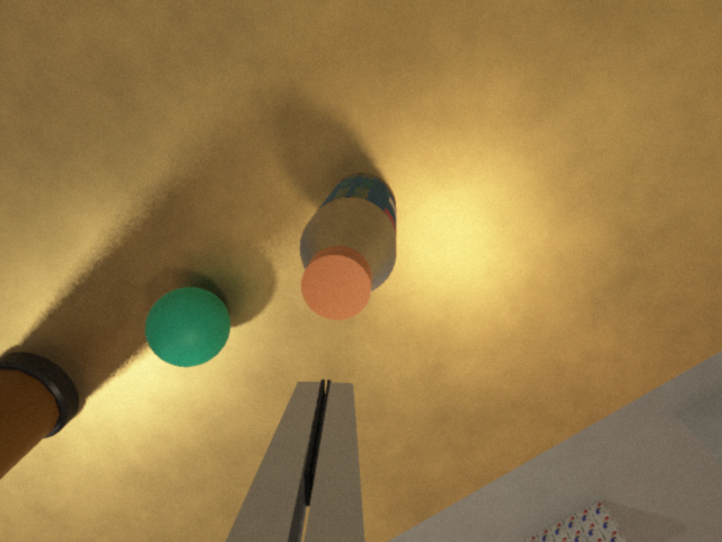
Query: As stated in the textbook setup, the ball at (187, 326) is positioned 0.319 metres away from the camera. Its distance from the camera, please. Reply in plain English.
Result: Measured from the camera, the ball at (187, 326) is 0.319 metres away.
